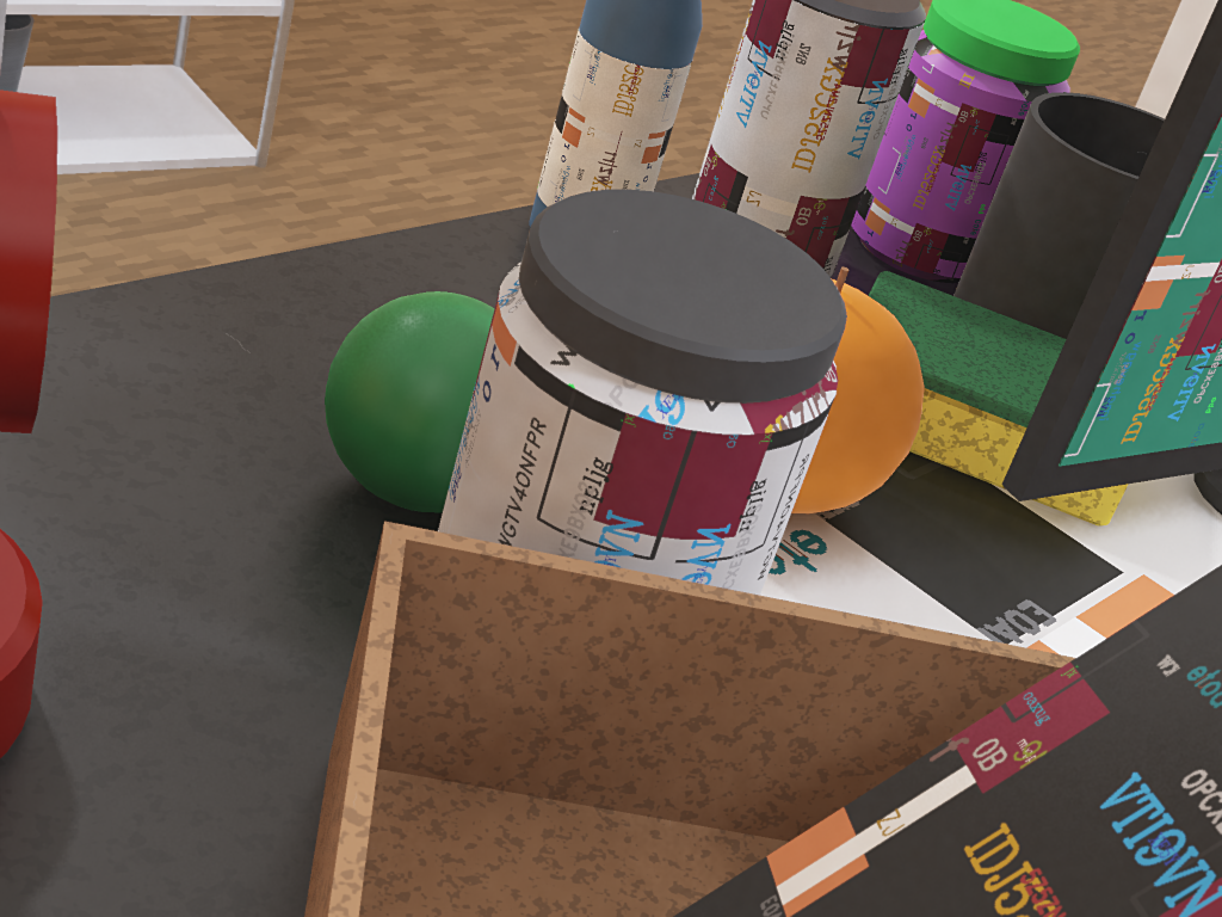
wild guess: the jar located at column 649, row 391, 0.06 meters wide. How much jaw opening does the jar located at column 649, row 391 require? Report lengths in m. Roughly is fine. 0.09
